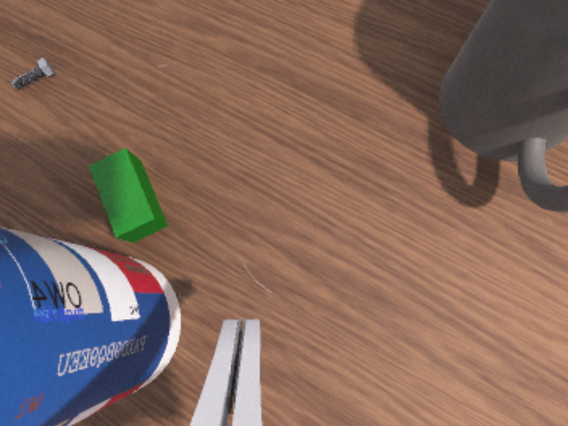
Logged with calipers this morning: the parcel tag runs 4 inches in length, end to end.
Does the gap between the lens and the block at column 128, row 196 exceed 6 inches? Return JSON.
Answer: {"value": true}
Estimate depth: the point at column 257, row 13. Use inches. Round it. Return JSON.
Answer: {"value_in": 9}
